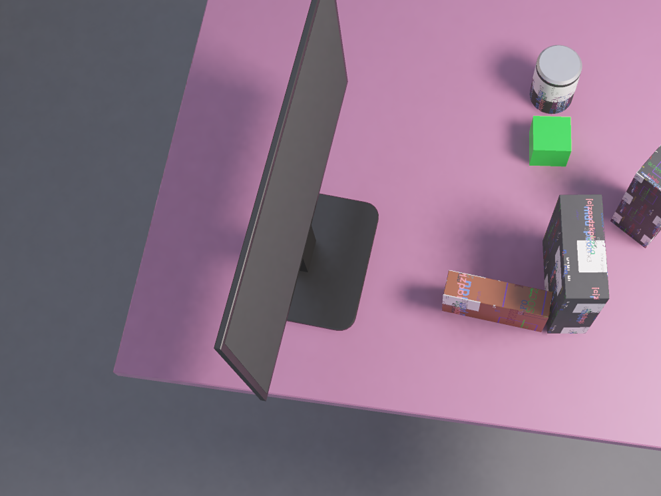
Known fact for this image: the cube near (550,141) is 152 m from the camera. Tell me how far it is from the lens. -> Roughly 152 centimetres. The 152 m figure must have the wrong number or unit.
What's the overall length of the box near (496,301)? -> 16 centimetres
